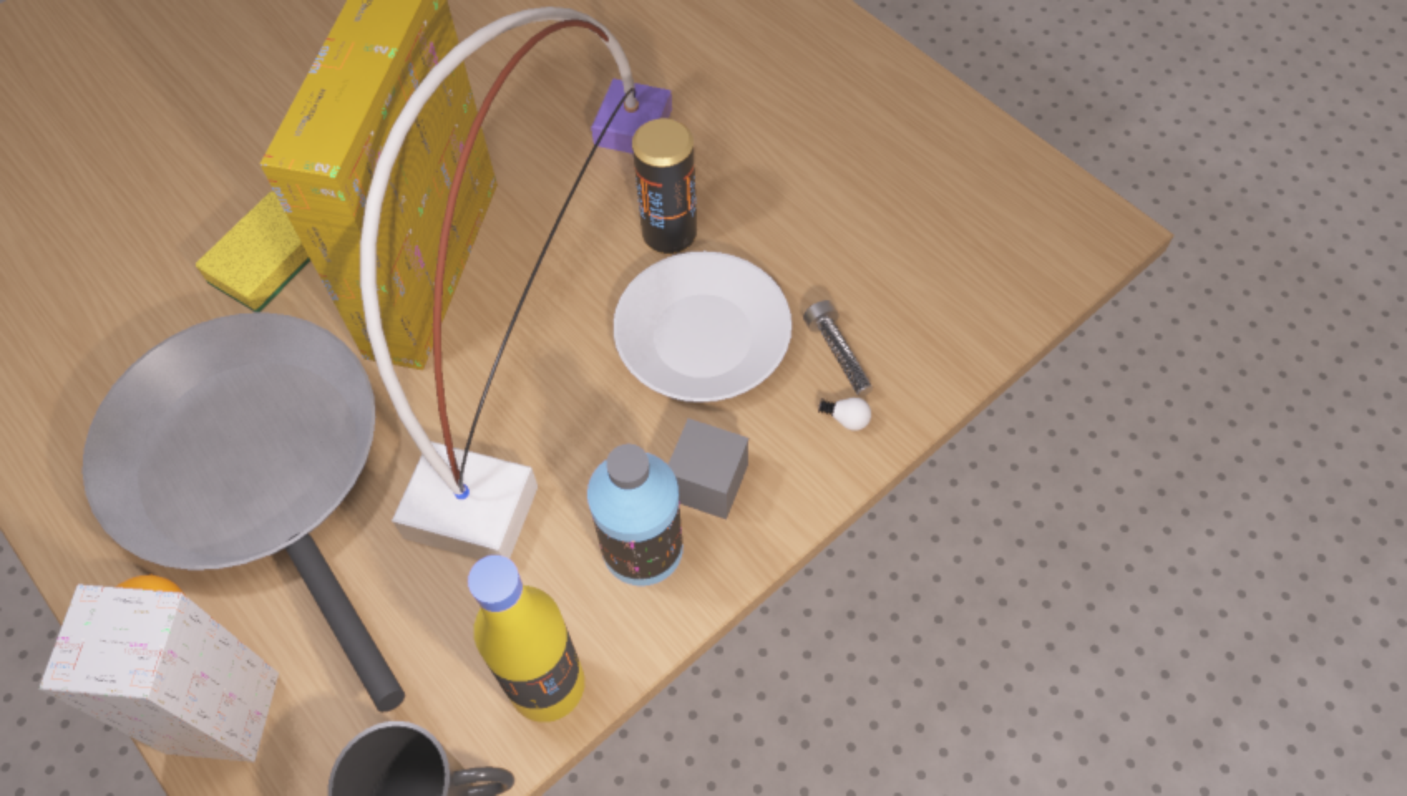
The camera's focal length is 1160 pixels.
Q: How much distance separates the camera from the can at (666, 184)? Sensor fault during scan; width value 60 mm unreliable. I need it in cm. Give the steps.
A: Actual size ≈ 5.0 cm
Opposite edges: (637, 188), (693, 184)
Apparent size = √((693 − 637)² + (188 − 184)²) = 56 px
Distance = focal length × actual size ÷ apparent size = 1160 × 5.0 ÷ 56 = 103.6 cm
